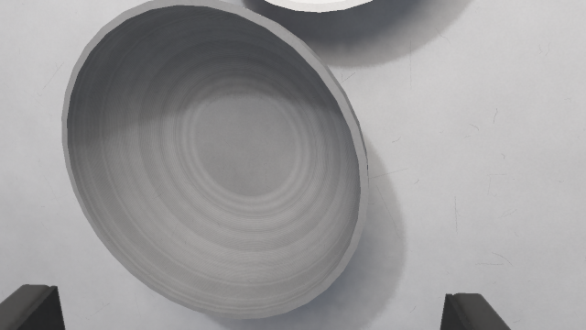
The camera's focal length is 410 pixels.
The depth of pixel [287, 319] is 0.25 m.
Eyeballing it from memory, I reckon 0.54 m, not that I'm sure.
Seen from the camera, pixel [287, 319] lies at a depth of 0.25 m.
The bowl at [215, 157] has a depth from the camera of 0.22 m.
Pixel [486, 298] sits 0.2 m from the camera.
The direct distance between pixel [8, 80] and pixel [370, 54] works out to 0.22 m.
